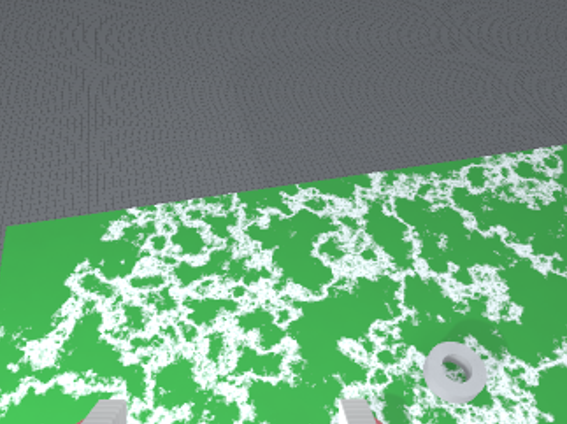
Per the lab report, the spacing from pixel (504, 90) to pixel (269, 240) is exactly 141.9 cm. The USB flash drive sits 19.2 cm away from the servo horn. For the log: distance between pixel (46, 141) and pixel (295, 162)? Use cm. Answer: 68.8
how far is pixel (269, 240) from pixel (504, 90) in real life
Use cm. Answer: 141.9
